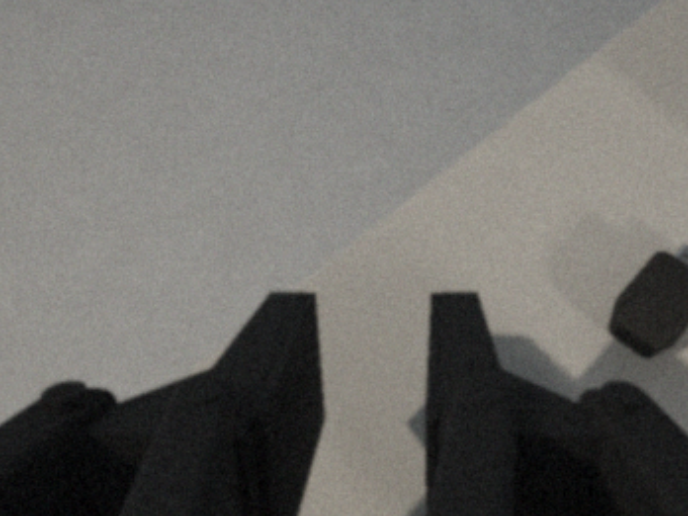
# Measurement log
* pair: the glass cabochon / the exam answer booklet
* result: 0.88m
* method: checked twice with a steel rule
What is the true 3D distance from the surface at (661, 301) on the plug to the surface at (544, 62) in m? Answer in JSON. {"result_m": 1.2}
